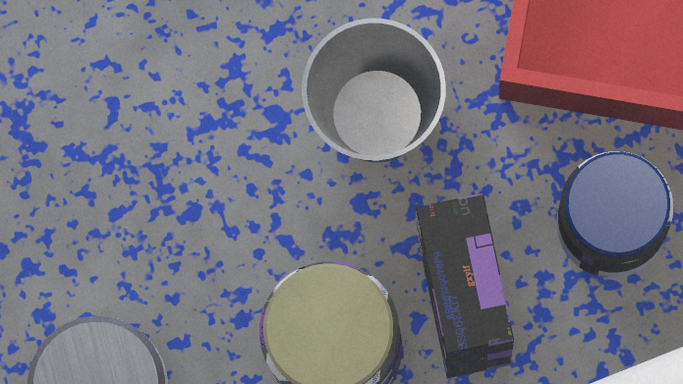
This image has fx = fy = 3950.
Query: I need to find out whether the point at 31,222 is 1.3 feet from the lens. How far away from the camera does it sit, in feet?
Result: 8.2 feet
